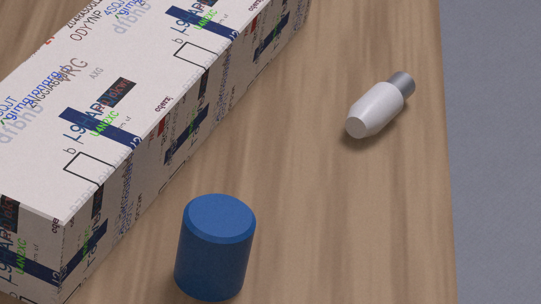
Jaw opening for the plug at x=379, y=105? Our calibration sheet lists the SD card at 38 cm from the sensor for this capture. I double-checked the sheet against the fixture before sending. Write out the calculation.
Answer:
Depth ≈ 49.0 cm
Edge pixels: (367, 91), (392, 118)
Apparent span = √((392 − 367)² + (118 − 91)²) = 37 px
Focal length ≈ 1360 px
Physical span = depth × apparent span ÷ focal length = 49.0 × 37 ÷ 1360 = 1.3 cm
